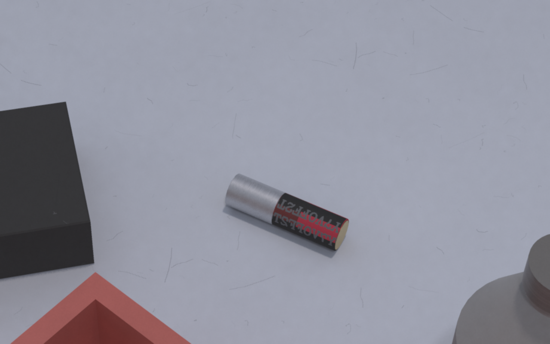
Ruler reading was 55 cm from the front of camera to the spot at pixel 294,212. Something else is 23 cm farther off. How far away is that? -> 78 cm
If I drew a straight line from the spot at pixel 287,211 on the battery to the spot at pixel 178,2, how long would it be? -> 14.2 cm
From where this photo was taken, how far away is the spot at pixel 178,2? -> 64.5 cm
